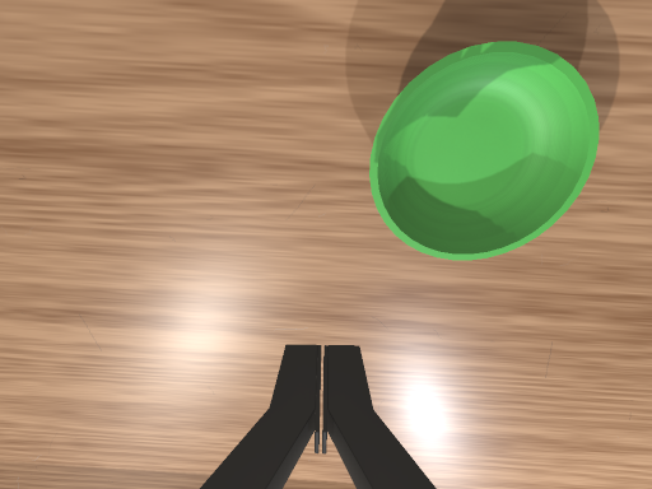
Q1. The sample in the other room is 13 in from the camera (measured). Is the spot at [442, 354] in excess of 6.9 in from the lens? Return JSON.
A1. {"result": true}

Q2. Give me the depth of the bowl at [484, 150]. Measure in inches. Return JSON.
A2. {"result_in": 5.8}

